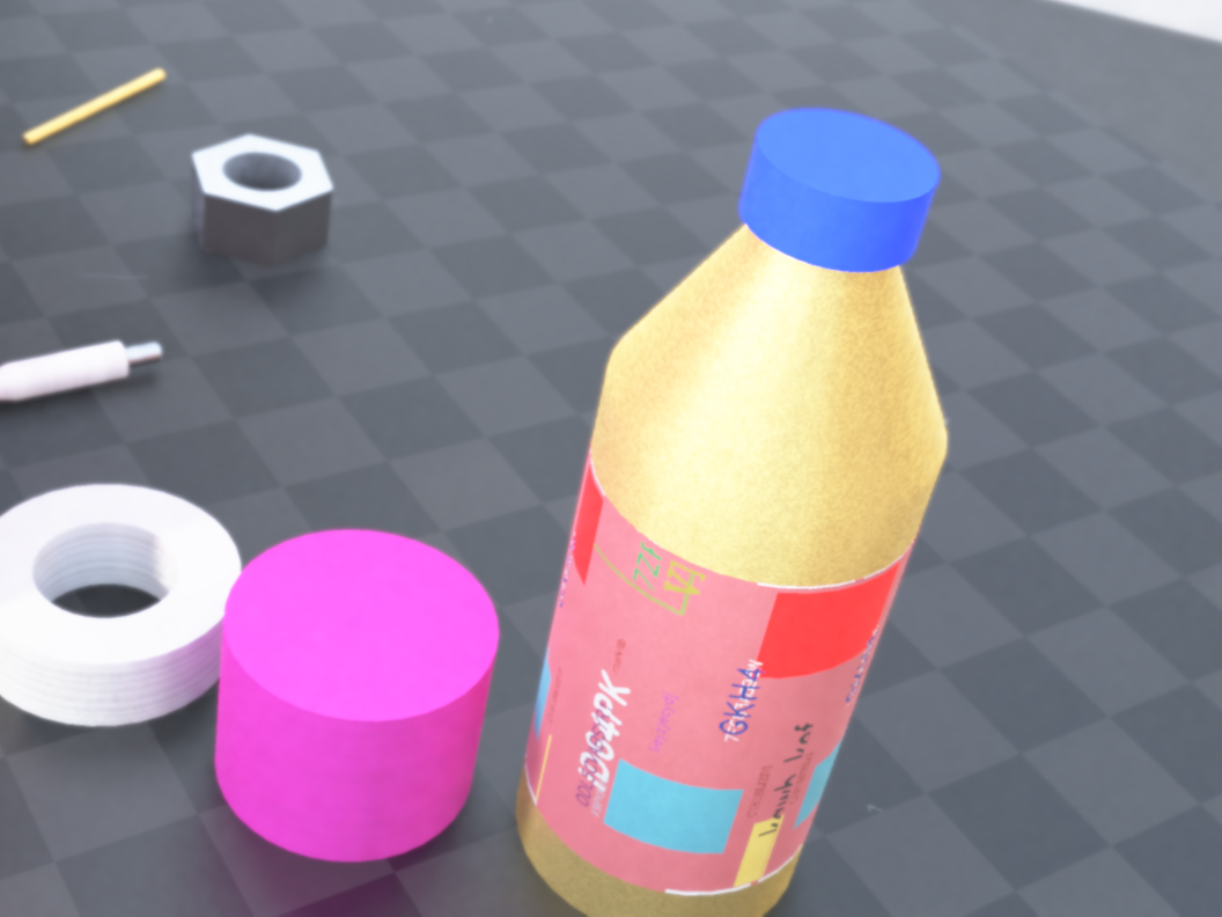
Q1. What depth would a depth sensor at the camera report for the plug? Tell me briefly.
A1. Maybe 0.472 meters.

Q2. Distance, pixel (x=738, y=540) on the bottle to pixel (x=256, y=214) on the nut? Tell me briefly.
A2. Approximately 0.272 meters.

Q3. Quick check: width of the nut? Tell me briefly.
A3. Something like 0.041 meters.

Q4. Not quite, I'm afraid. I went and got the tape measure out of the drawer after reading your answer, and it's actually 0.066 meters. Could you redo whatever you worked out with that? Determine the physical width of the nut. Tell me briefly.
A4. Using the given value, 0.066 meters.

